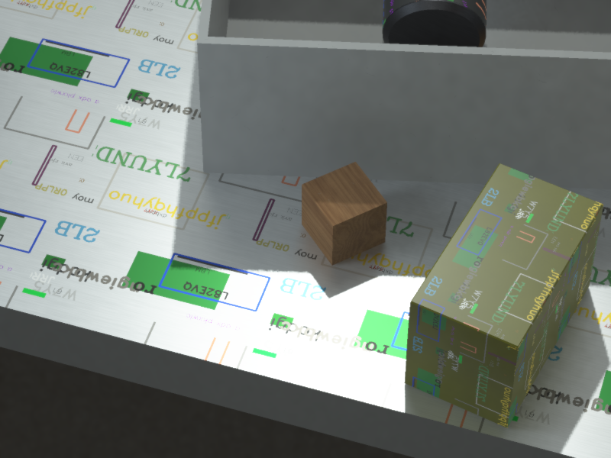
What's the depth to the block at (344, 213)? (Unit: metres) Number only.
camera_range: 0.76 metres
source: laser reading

0.76

